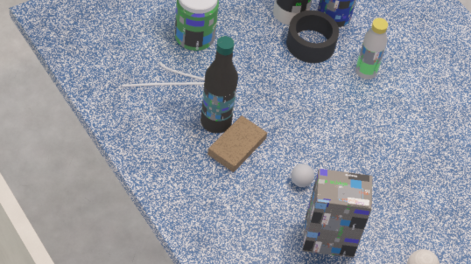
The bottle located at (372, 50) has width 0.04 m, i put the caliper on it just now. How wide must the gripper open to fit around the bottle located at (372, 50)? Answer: 0.04 m wide.
